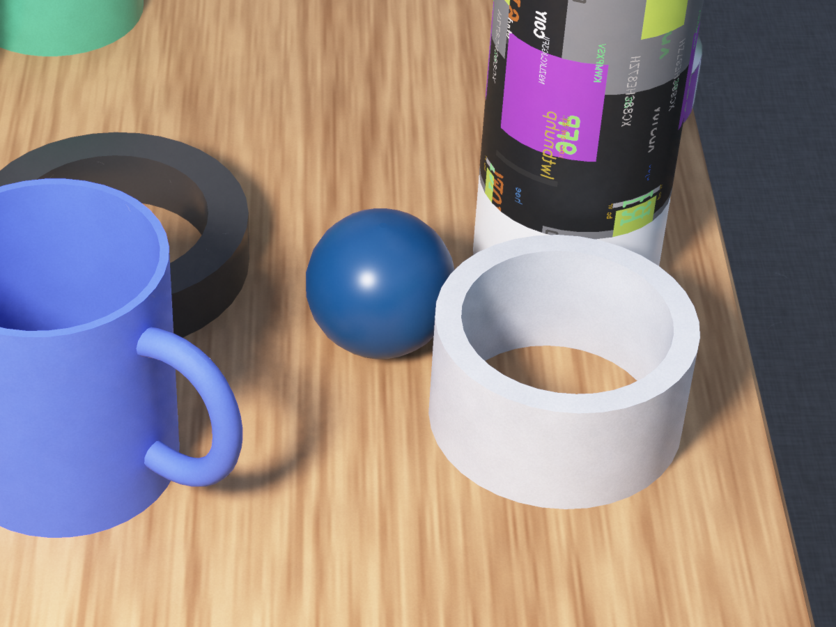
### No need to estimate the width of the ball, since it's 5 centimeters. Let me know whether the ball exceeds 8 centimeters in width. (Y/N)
N.

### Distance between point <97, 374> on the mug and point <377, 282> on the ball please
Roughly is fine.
Approximately 12 centimeters.

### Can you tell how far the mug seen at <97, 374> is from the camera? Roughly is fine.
Approximately 64 centimeters.

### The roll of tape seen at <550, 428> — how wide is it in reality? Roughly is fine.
Approximately 9 centimeters.

